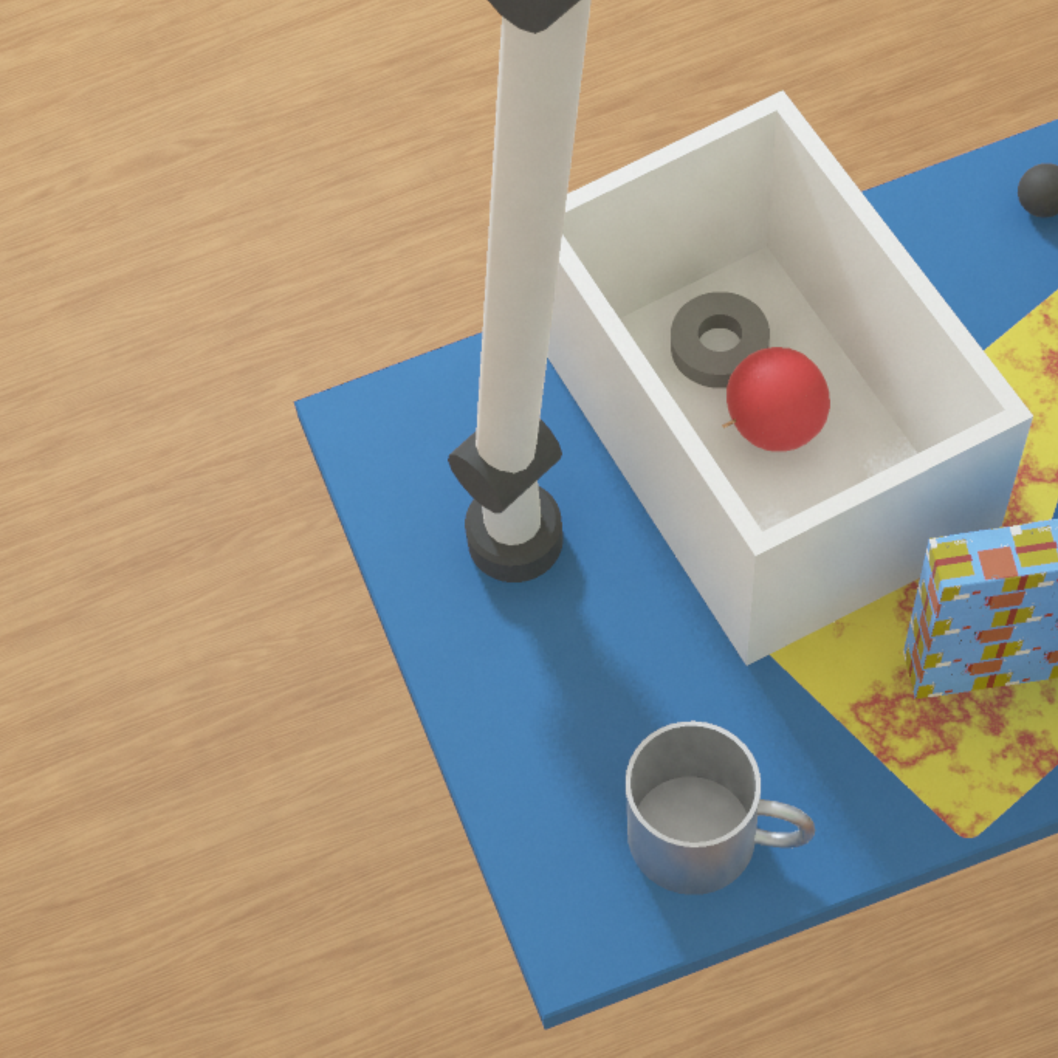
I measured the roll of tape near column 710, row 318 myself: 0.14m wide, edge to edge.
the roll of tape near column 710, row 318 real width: 0.14m
